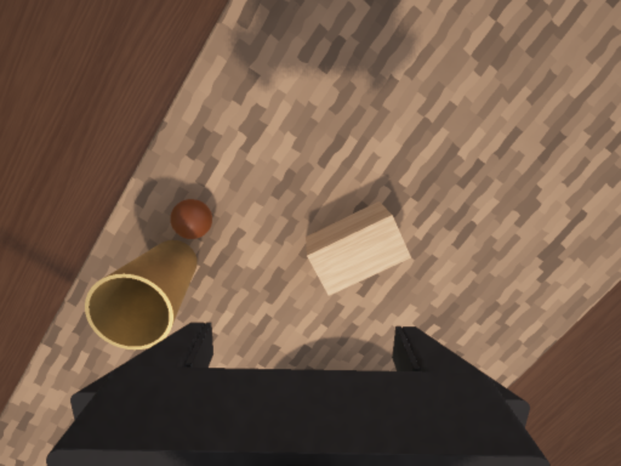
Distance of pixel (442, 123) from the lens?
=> About 13.7in
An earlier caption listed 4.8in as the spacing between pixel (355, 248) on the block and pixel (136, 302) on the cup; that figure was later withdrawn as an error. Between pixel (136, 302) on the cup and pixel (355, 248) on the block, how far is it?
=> About 8.4in
